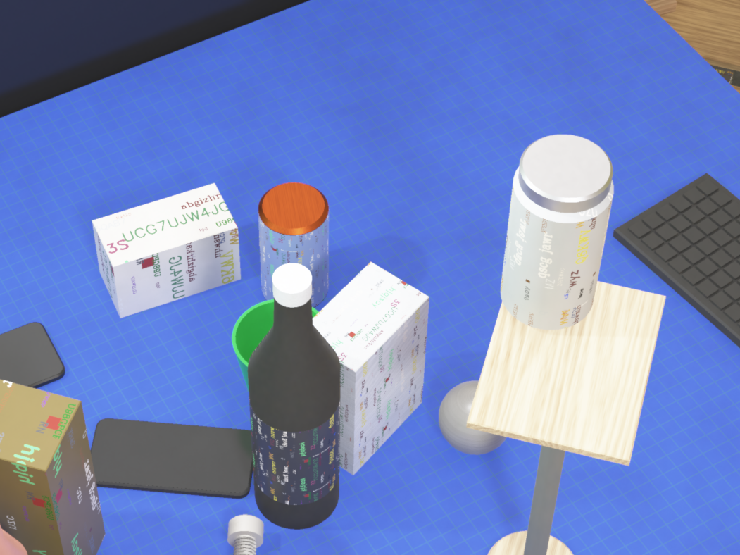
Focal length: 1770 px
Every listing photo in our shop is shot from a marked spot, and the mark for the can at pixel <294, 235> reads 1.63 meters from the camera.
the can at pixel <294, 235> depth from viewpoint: 1.63 meters
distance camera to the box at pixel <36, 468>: 1.36 meters
